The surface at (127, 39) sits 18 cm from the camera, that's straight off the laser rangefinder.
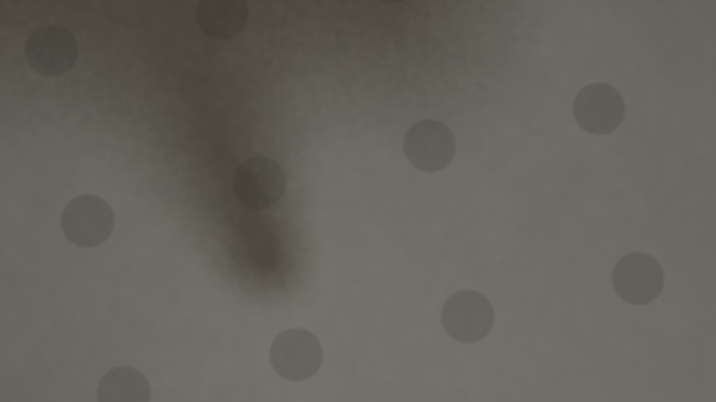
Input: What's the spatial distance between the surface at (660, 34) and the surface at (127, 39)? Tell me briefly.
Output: The Euclidean distance from the surface at (660, 34) to the surface at (127, 39) measures 13 cm.
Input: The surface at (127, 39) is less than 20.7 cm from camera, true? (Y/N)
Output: Y.
